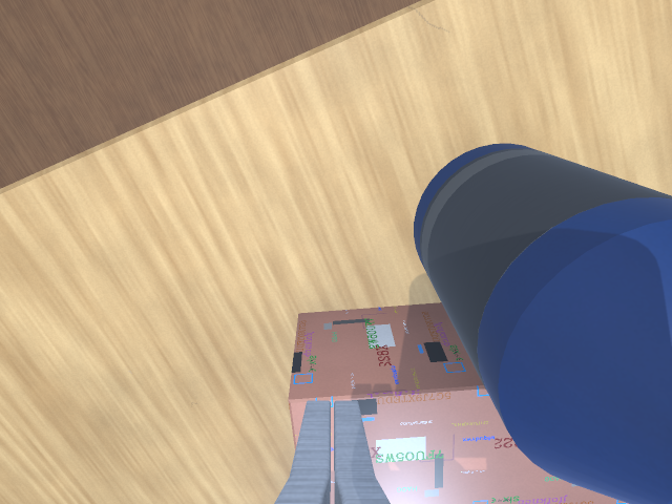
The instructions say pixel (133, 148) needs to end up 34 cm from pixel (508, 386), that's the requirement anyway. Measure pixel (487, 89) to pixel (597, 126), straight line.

4.8 cm.

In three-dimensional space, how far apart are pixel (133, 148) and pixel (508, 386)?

16.1 cm.

